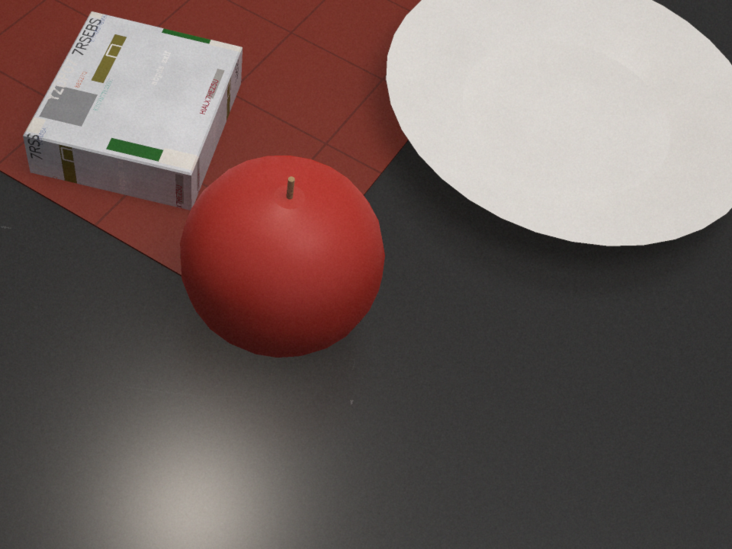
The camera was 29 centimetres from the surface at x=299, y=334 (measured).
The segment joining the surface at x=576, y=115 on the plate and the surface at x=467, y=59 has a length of 5 centimetres.
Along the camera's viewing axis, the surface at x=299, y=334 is 29 centimetres out.
